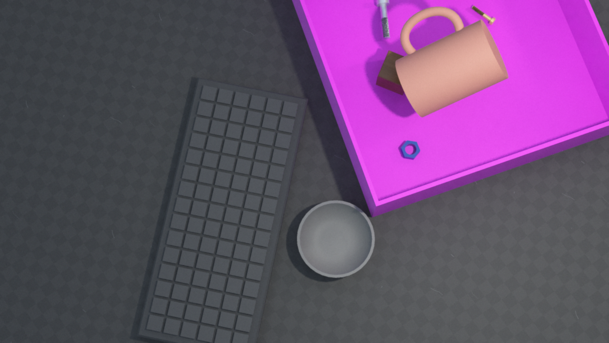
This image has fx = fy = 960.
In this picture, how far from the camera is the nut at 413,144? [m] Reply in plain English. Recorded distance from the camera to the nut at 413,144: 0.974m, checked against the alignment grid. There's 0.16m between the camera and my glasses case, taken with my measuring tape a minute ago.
Along the camera's viewing axis, the nut at 413,144 is 0.974m out.
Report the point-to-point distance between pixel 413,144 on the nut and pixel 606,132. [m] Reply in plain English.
In the real scene, pixel 413,144 on the nut and pixel 606,132 are separated by 0.193m, point to point.
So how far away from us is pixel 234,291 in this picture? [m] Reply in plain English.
The depth of pixel 234,291 is 0.94m.
